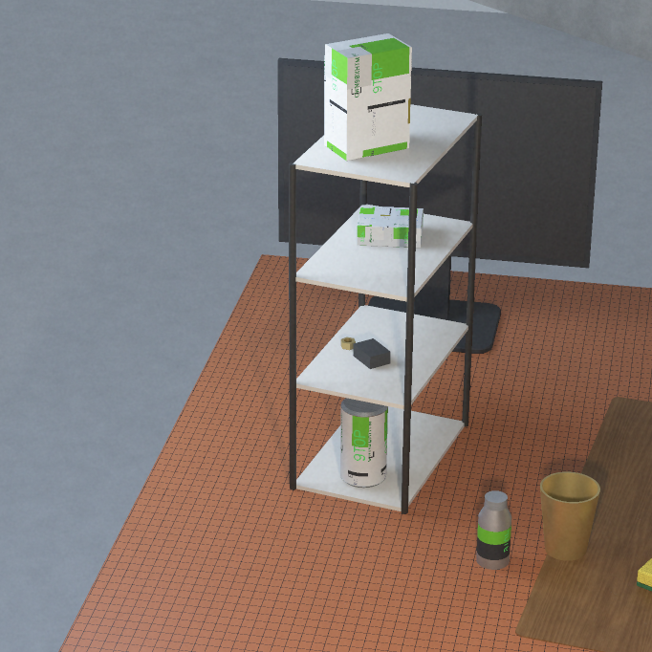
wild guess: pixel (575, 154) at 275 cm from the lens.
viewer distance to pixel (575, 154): 321 cm.
